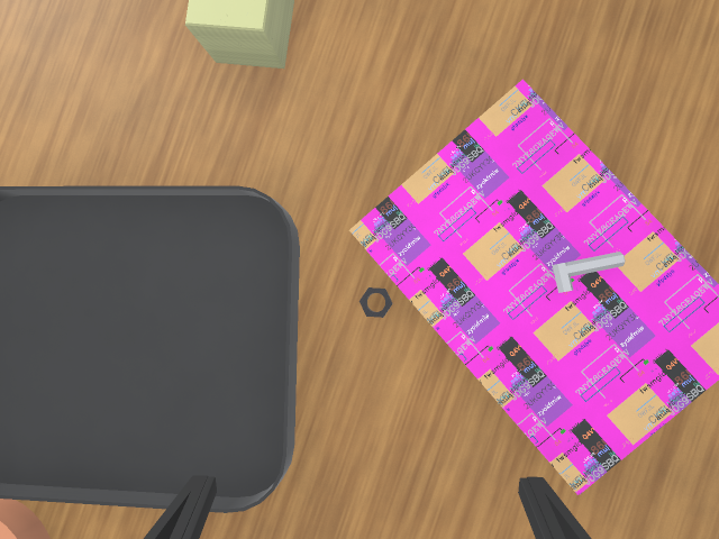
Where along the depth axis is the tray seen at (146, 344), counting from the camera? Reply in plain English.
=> Seen from the camera, the tray seen at (146, 344) lies at a depth of 367 mm.
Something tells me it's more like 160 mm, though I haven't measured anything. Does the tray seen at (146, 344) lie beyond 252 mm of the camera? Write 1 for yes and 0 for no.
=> 1
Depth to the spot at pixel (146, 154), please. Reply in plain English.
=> The z-distance from the camera to the spot at pixel (146, 154) is 379 mm.
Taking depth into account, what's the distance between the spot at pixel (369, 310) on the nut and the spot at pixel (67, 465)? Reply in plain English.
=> A straight line from the spot at pixel (369, 310) on the nut to the spot at pixel (67, 465) would be 241 mm long.
